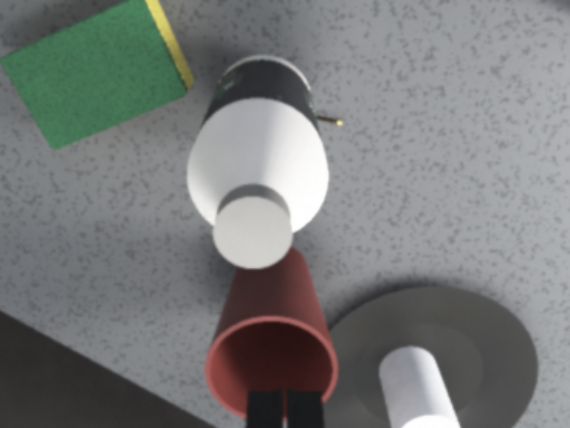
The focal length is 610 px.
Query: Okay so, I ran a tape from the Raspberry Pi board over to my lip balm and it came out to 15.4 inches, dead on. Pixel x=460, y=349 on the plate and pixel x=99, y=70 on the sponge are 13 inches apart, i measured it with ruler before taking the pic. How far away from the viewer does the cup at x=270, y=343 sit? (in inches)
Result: 16.4
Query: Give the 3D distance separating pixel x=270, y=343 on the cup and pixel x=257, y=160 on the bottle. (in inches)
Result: 8
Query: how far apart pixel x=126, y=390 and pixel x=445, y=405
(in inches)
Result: 21.8
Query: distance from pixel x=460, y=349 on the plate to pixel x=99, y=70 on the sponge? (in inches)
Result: 13
